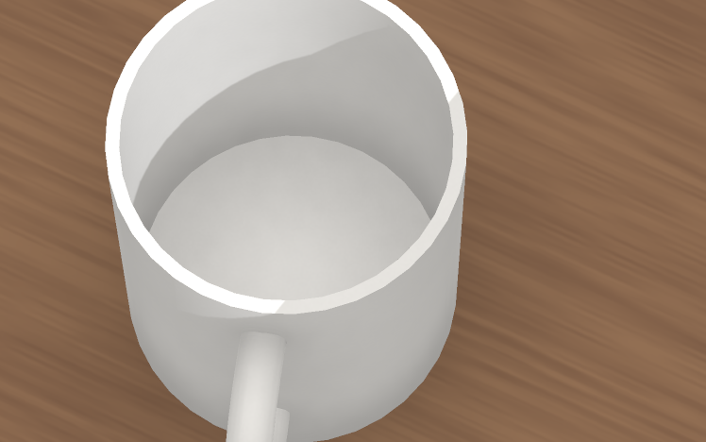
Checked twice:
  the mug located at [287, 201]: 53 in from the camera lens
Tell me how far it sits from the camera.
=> 53 in
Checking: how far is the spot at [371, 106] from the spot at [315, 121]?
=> About 1.4 in
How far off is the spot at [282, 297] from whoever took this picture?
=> About 52.6 in
